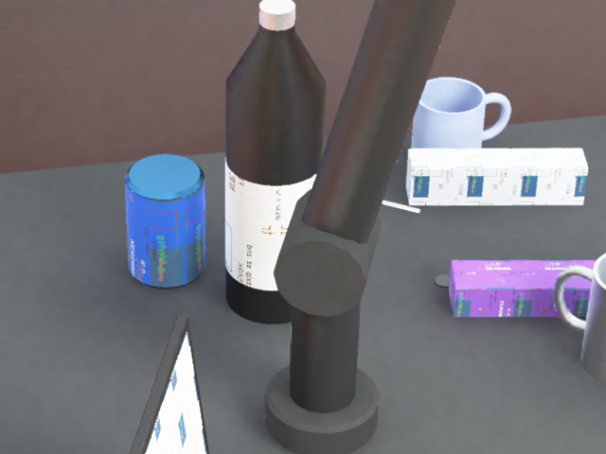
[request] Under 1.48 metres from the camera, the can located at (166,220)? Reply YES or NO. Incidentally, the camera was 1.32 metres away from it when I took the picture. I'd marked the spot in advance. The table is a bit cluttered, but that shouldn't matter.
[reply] YES
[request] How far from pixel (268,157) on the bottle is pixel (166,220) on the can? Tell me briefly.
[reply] The distance from pixel (166,220) on the can to pixel (268,157) on the bottle is 0.12 metres.
